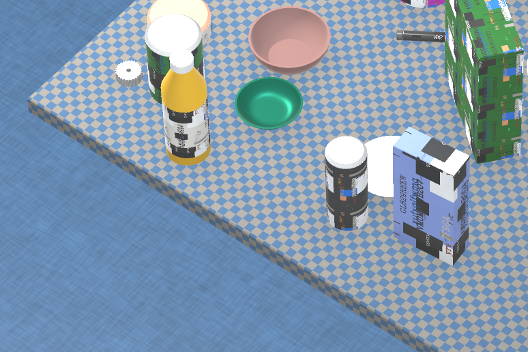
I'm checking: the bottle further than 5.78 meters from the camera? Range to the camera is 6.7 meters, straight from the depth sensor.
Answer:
yes
